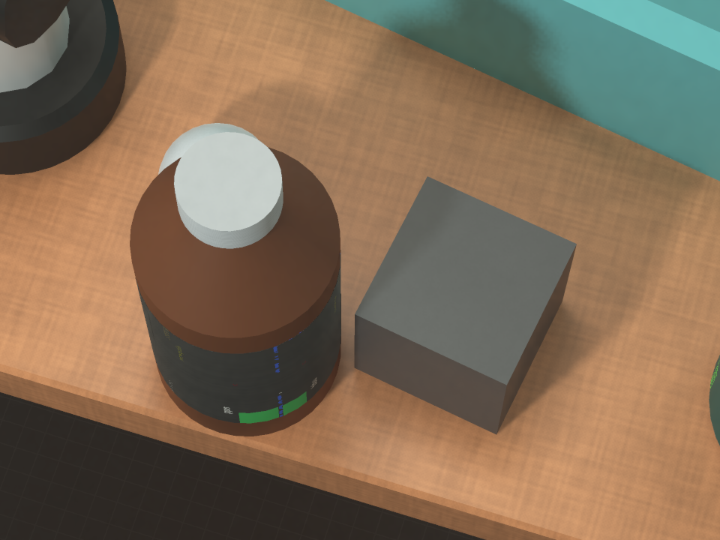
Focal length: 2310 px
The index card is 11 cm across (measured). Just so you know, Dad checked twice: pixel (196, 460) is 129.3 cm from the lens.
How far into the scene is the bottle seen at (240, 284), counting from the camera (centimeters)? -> 49.2 cm.
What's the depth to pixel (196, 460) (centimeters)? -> 129.3 cm.
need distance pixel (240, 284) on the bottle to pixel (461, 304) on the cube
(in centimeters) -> 6.9 cm.
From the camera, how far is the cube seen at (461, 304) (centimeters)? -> 53.9 cm.
